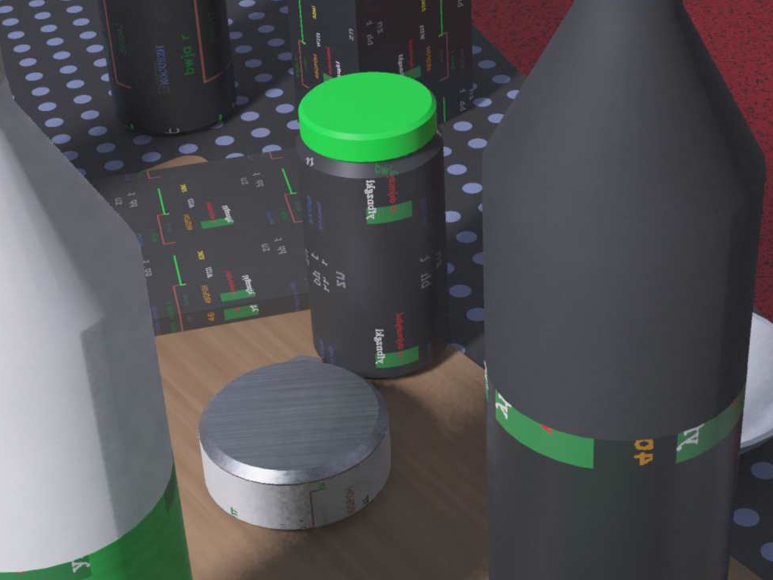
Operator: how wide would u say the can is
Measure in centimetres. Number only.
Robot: 8.2
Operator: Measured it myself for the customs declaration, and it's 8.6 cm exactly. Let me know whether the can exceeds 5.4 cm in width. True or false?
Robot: True.
